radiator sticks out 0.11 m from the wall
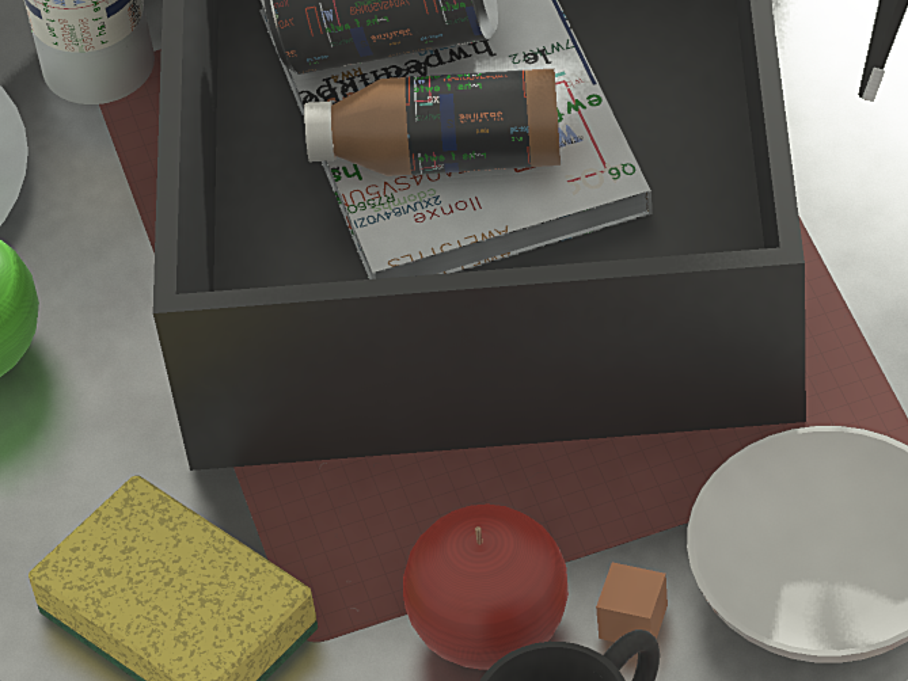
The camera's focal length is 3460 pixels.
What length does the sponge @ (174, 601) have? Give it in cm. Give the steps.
Depth ≈ 160.2 cm
Endpoints: (74, 530), (275, 670)
Span in pixels = √((275 − 74)² + (670 − 530)²) = 245 px
Actual span = depth × span in pixels ÷ focal length = 160.2 × 245 ÷ 3460 = 11.3 cm
